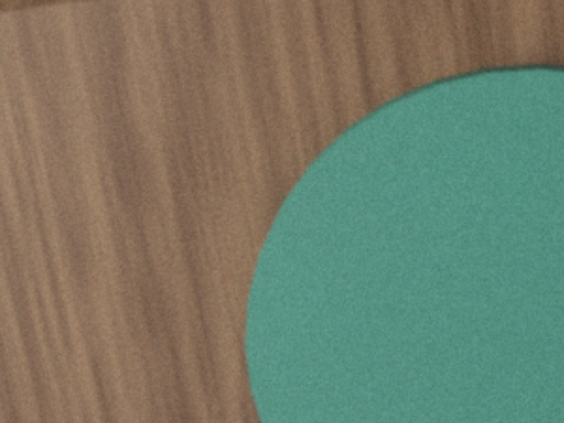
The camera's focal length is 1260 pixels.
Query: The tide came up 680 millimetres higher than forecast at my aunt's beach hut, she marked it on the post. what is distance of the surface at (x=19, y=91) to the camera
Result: Approximately 192 millimetres.
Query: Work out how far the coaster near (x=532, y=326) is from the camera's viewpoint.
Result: Approximately 187 millimetres.
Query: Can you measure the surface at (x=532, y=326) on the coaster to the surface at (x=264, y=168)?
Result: Approximately 47 millimetres.
